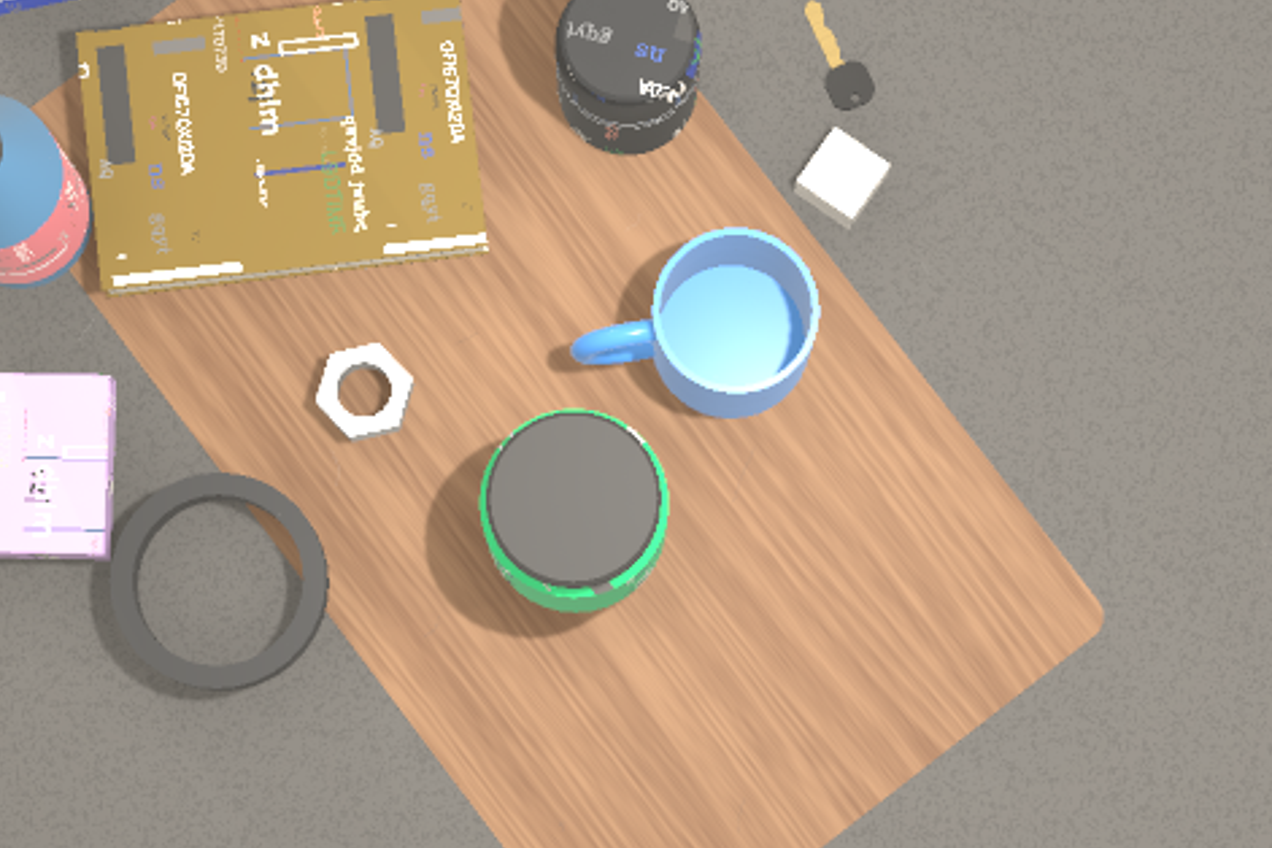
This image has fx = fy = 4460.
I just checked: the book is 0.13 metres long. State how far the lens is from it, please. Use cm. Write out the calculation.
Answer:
Real span = 13.0 cm (as stated)
Endpoints: (90, 165), (471, 121)
Span in the image = √((471 - 90)² + (165 - 121)²) = 384 px
Distance = focal length · real span / span in the image = 4460 · 13.0 / 384 = 151.0 cm
